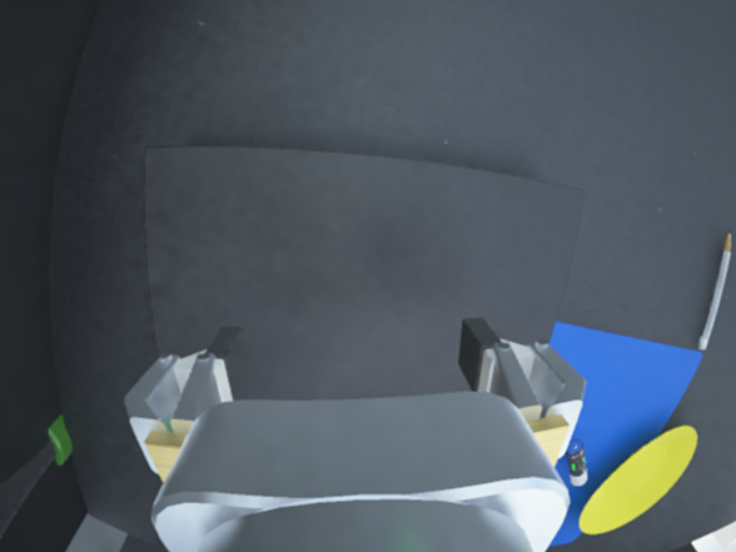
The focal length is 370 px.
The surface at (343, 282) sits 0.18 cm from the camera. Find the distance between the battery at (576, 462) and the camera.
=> 0.29 m
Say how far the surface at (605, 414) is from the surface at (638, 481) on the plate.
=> 0.19 m
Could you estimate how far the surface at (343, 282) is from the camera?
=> I think there's been a mix-up: it looks like 0.18 m, not 0.18 cm.
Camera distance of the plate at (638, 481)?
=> 0.34 m
